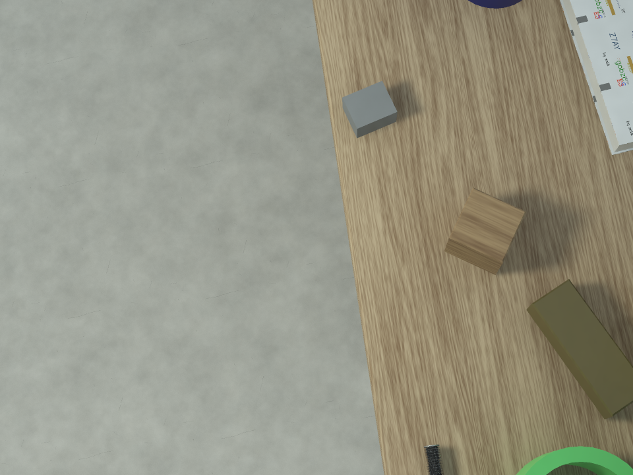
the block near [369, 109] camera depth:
0.816 m.
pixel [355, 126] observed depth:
0.815 m.
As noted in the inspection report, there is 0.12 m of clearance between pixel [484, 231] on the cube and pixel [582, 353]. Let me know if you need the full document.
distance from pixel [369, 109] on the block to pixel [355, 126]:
0.019 m.
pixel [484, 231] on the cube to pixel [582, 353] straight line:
0.12 m.
